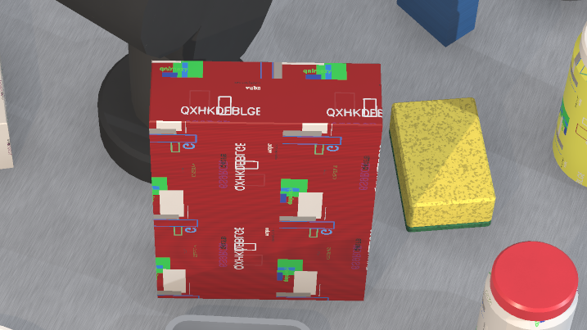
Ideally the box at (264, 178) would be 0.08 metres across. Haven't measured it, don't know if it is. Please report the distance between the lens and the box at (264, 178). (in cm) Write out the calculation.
Actual size ≈ 16.0 cm
Edges: (151, 179), (375, 182)
Size in the image = sqrt((375 - 151)^2 + (182 - 179)^2) = 224 px
Focal length ≈ 1960 px
Depth = focal length * actual size / size in the image = 1960 * 16.0 / 224 = 140.0 cm
